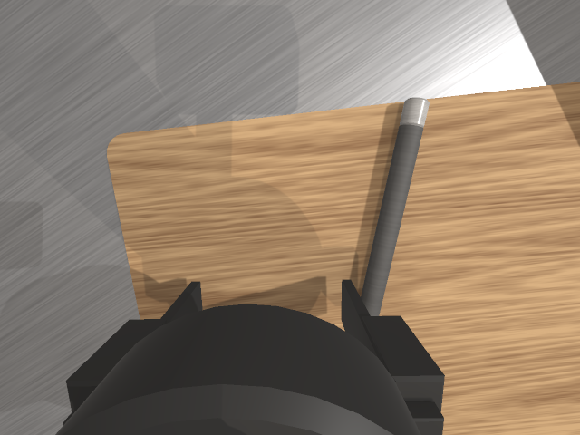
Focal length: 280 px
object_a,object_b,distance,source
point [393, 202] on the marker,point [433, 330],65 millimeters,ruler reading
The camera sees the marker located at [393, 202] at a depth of 110 millimeters.
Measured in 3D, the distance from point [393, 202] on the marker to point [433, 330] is 65 millimeters.
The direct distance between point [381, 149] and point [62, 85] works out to 132 millimeters.
